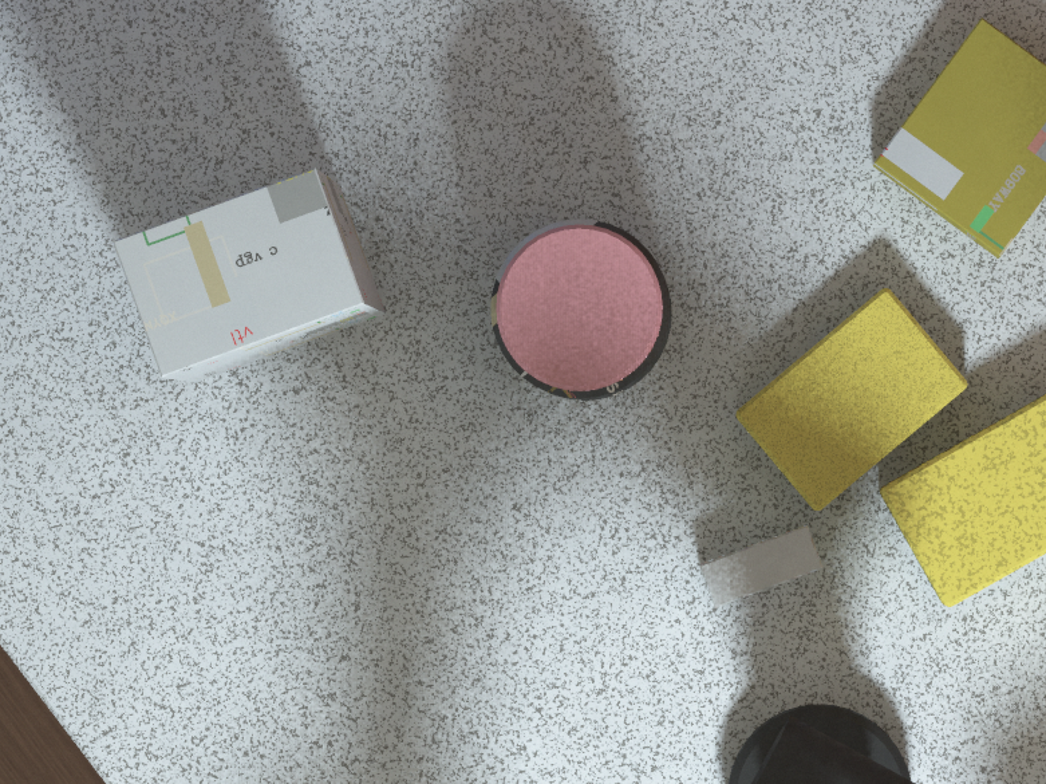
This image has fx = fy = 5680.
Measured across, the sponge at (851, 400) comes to 0.06 m.
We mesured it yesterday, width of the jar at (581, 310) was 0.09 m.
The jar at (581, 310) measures 0.09 m across.
